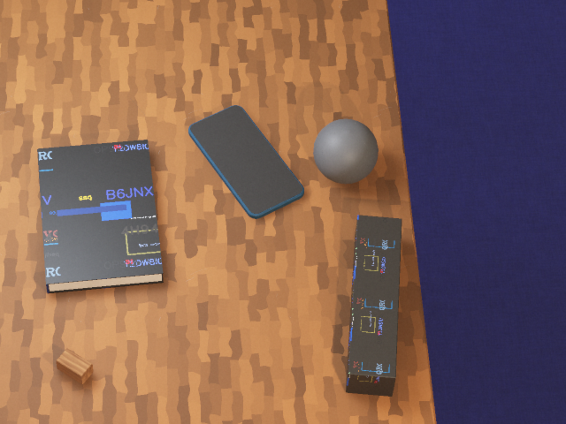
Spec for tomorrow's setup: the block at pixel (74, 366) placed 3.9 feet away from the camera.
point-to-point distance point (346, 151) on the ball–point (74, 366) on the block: 1.2 feet.
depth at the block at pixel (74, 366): 5.2 feet.
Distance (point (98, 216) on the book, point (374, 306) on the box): 1 foot.
